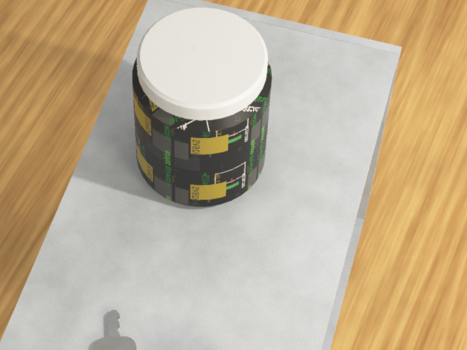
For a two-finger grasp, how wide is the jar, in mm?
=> 83 mm
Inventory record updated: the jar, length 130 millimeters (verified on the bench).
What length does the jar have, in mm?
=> 130 mm
